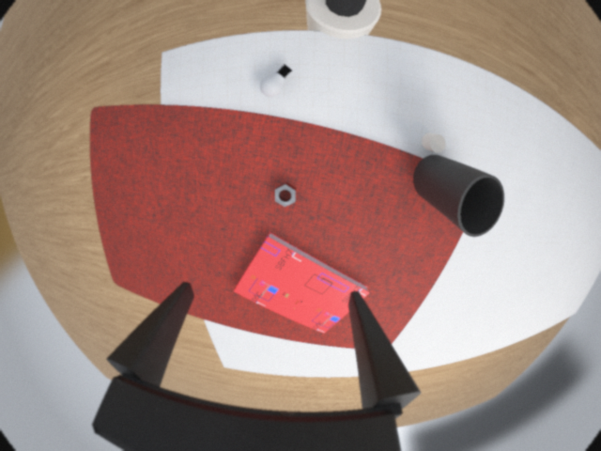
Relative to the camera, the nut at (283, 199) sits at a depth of 29.2cm.
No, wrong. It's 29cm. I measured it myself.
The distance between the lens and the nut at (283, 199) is 29cm.
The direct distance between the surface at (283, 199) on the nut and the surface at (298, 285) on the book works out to 13.5cm.
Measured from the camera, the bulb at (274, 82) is 21.3cm away.
